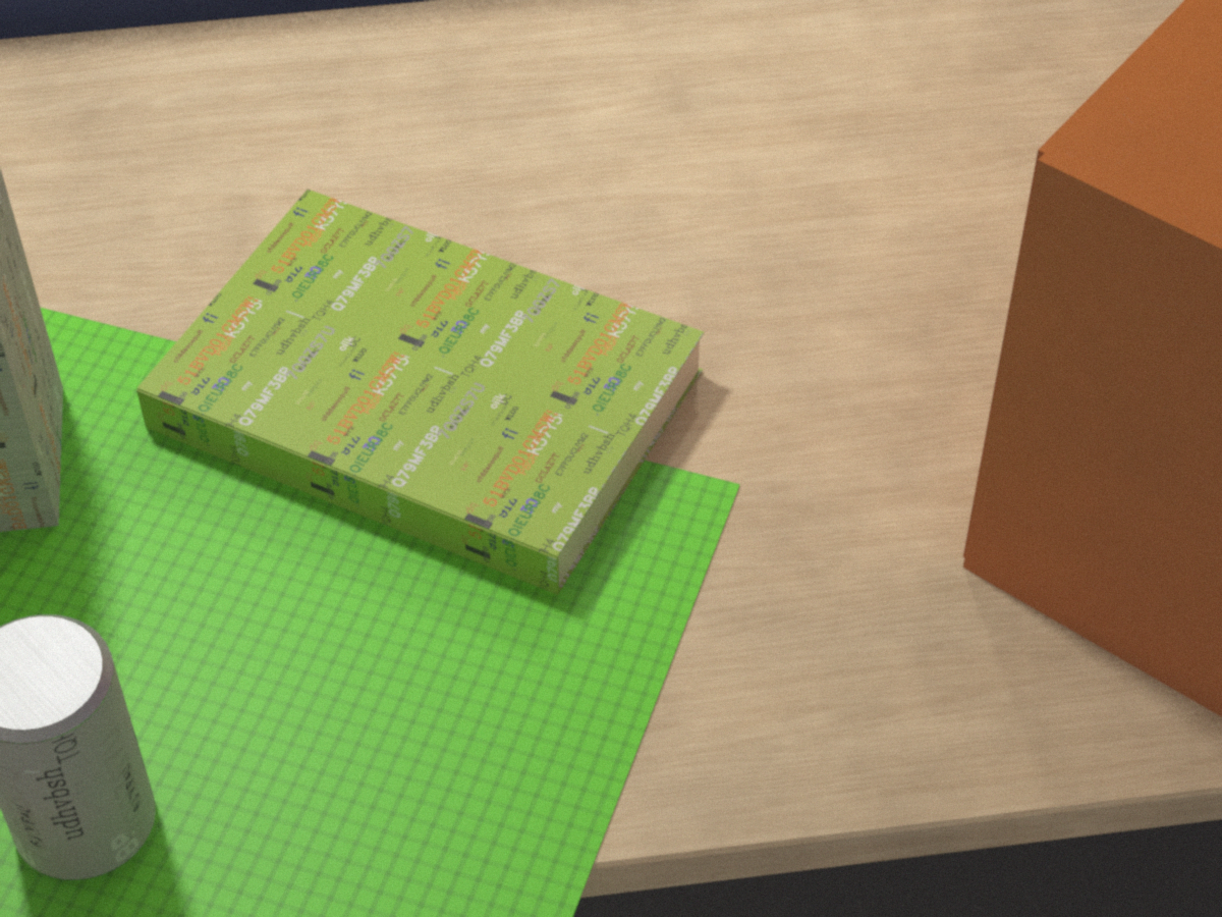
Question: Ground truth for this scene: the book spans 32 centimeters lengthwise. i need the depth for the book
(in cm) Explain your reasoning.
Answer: True size = 32.0 cm (given)
Edge pixels: (217, 295), (639, 467)
Apparent size = sqrt((639 - 217)**2 + (467 - 295)**2) = 456 px
Focal length ~ 2270 px
Depth = focal length * true size / apparent size = 2270 * 32.0 / 456 = 159.3 cm
